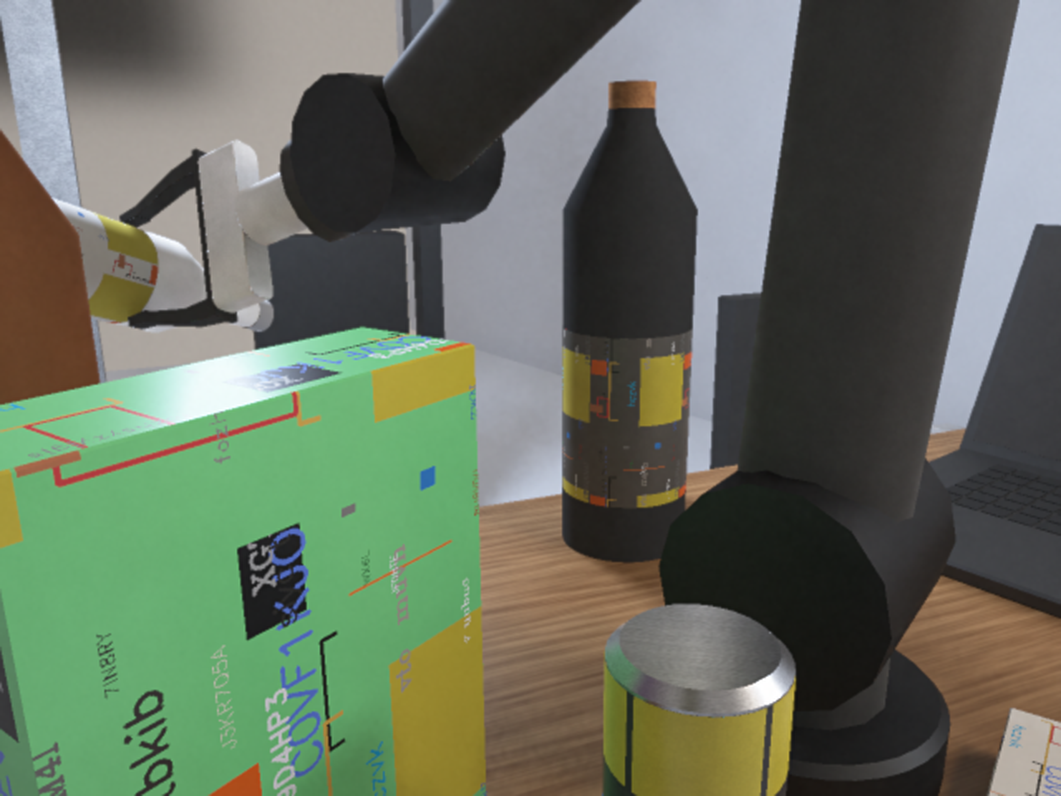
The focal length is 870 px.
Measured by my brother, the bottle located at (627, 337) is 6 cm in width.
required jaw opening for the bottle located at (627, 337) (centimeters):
6
